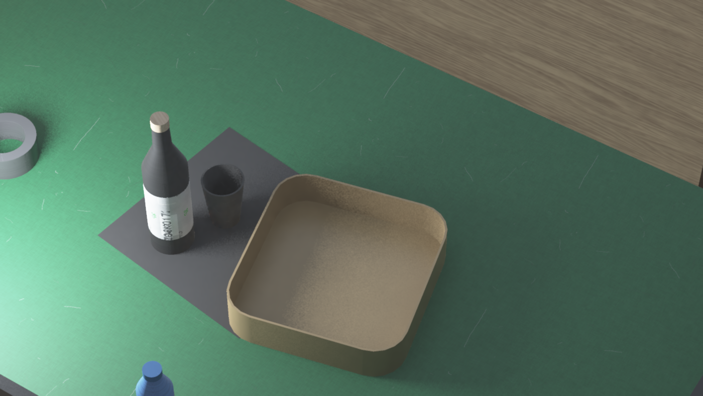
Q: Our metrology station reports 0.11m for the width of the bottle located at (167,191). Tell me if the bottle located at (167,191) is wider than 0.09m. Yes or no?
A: Yes.
